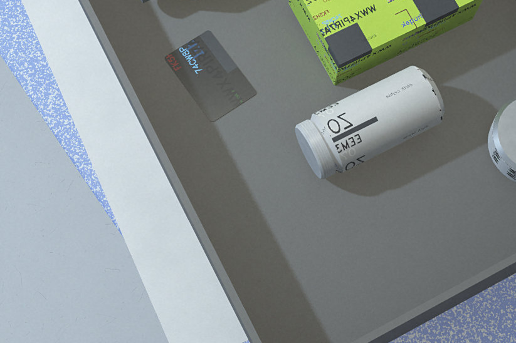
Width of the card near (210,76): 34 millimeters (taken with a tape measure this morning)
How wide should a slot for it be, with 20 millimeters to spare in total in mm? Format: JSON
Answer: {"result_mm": 54}
